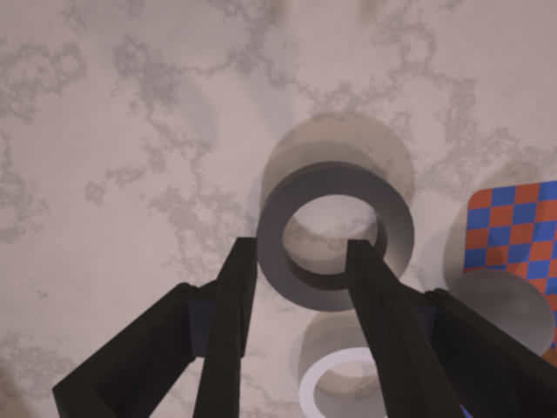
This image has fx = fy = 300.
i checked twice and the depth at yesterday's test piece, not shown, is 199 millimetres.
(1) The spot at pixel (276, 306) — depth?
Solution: 262 millimetres
